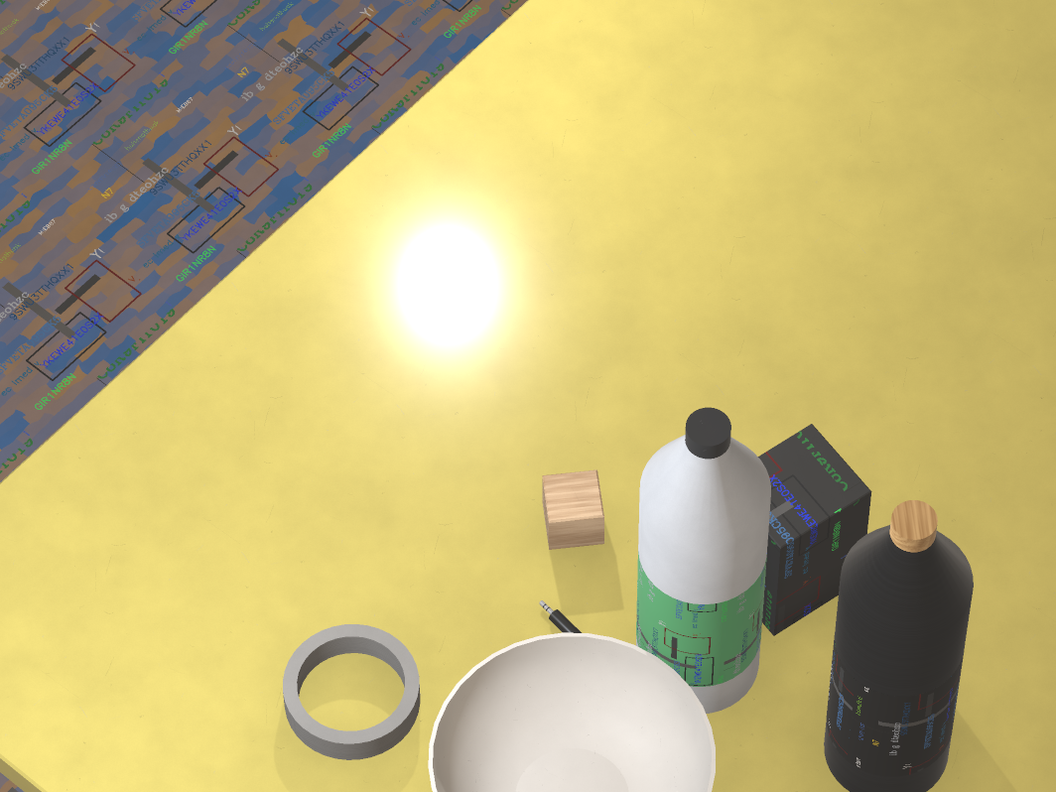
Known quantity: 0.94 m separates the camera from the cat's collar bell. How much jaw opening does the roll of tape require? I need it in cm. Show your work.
Depth ≈ 317.3 cm
Opposite edges: (283, 692), (419, 692)
Size in pixels = 419 − 283 = 136 px
Focal length ≈ 4520 px
True size = depth × size in pixels ÷ focal length = 317.3 × 136 ÷ 4520 = 9.5 cm
